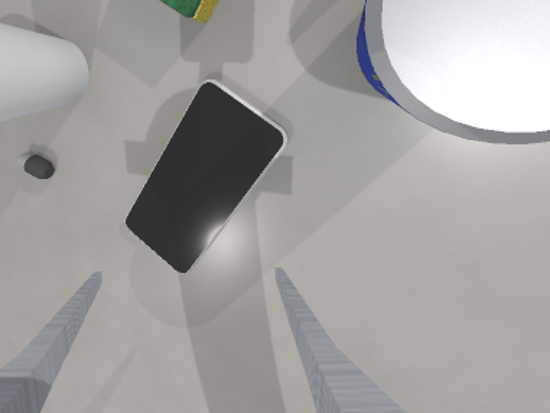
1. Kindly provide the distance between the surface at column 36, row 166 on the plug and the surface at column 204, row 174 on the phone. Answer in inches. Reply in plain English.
As the crow flies, the surface at column 36, row 166 on the plug to the surface at column 204, row 174 on the phone is 6.4 inches.
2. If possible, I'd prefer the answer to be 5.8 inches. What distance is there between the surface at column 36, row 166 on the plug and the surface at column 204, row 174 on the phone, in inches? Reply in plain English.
The distance from the surface at column 36, row 166 on the plug to the surface at column 204, row 174 on the phone is 6.4 inches.
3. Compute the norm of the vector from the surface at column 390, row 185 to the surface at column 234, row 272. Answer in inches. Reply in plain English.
Going straight from the surface at column 390, row 185 to the surface at column 234, row 272 covers 5.2 inches.
